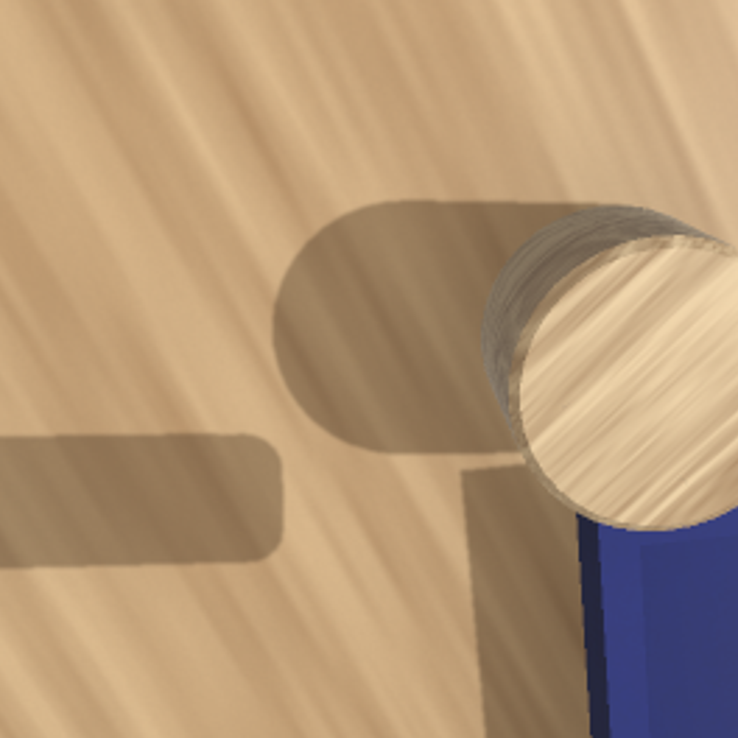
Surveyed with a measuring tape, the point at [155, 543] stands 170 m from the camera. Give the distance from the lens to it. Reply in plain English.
Roughly 170mm. The 170 m figure must have the wrong number or unit.
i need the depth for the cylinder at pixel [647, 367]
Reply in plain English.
Maybe 133mm.
